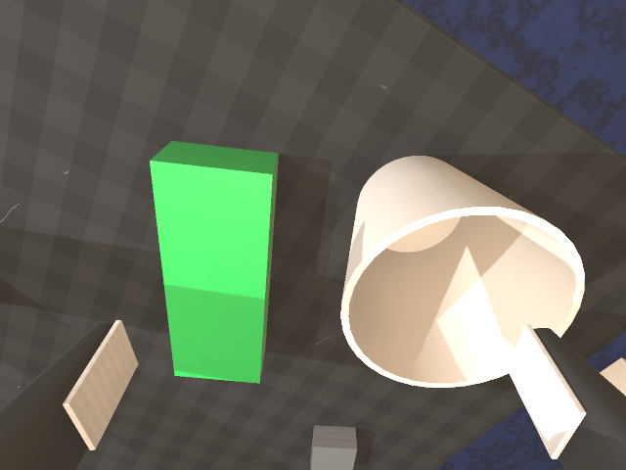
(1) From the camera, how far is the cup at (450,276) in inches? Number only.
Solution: 8
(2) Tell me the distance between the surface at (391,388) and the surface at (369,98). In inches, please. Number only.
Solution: 9
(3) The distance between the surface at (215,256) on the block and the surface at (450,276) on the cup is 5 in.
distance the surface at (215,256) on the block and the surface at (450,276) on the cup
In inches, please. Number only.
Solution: 5
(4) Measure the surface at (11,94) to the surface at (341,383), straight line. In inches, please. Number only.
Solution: 11
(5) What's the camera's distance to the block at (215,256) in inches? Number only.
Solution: 8
